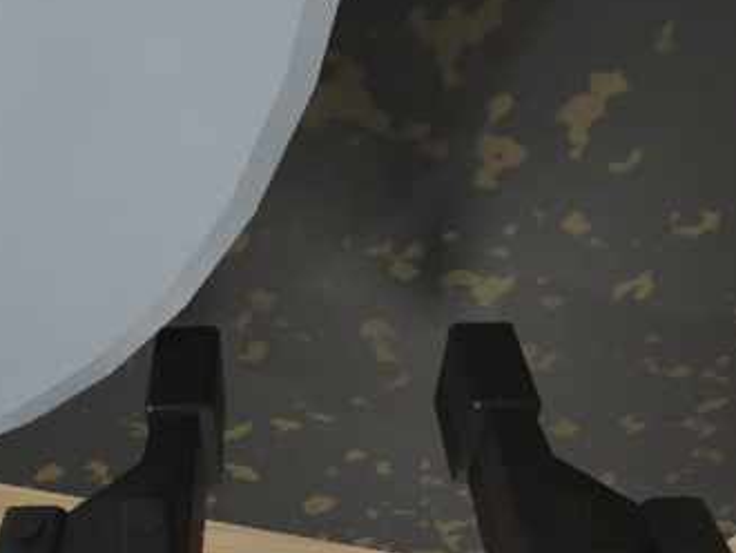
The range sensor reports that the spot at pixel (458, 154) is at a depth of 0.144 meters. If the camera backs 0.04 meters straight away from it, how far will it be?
0.184 meters.
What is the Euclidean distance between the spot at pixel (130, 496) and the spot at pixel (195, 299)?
Approximately 0.056 meters.
